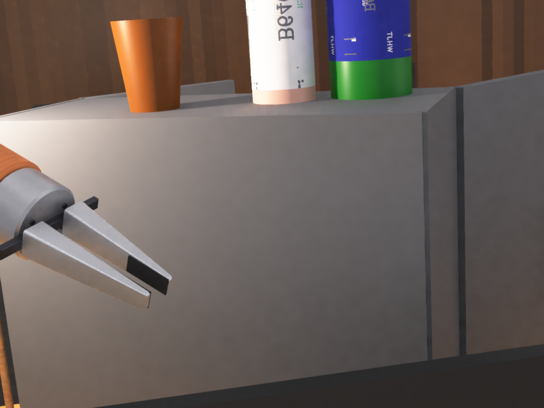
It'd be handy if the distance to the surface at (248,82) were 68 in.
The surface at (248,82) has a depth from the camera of 136.5 in.
